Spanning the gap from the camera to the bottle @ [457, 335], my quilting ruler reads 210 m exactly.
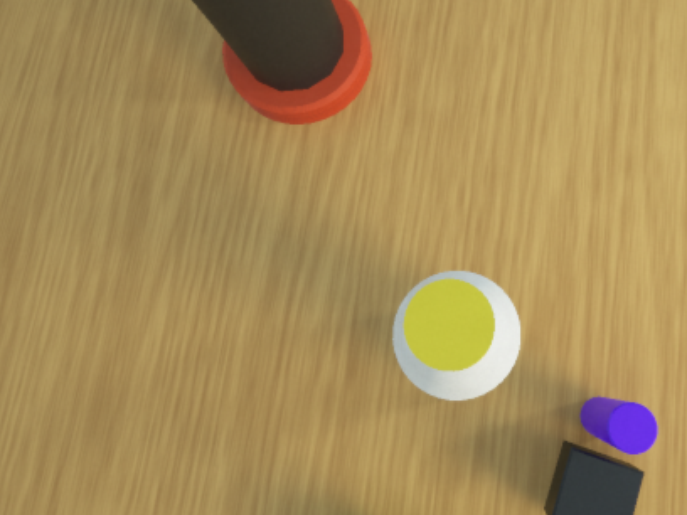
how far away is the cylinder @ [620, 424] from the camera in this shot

263 millimetres.

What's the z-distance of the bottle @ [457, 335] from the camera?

I think there's been a mix-up: it looks like 208 millimetres, not 210 m.

